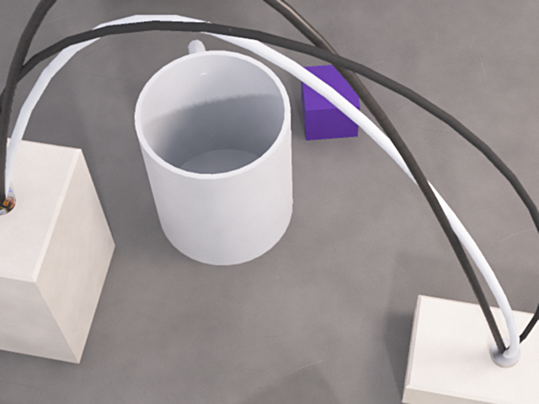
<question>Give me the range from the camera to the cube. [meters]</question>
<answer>0.685 m</answer>
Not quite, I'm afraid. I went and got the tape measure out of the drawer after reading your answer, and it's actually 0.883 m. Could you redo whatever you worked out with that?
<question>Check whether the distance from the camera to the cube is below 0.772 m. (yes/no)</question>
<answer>no</answer>
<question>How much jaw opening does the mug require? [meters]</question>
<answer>0.113 m</answer>
